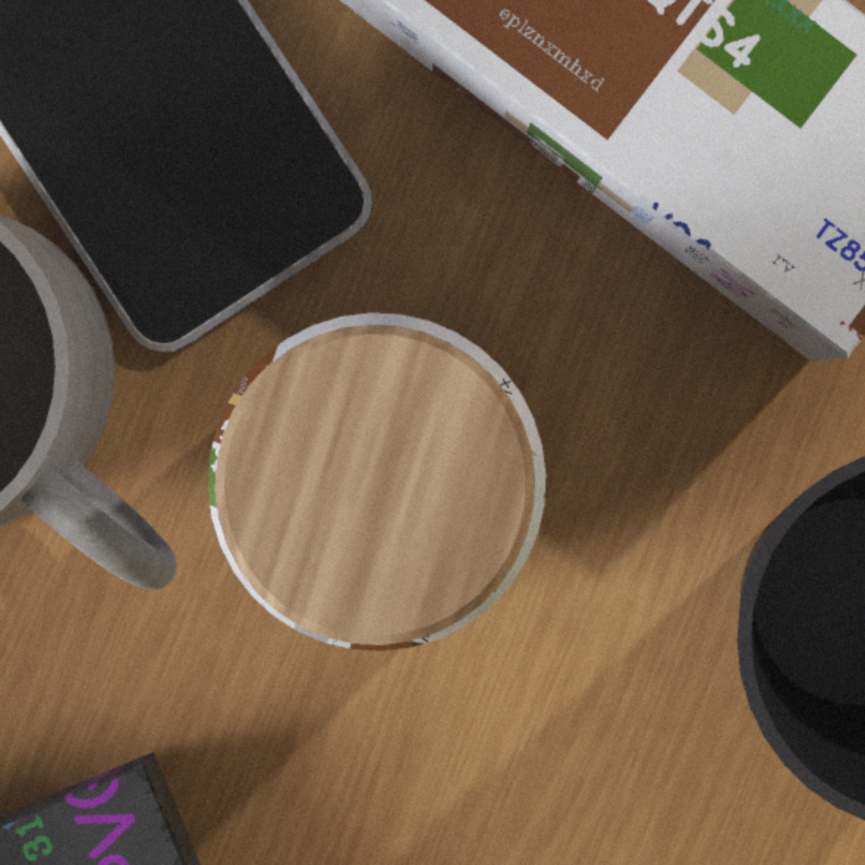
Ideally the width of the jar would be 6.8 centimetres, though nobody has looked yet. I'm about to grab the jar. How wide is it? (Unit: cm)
6.7 centimetres
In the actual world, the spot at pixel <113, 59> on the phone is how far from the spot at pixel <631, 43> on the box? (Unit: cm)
13.8 centimetres
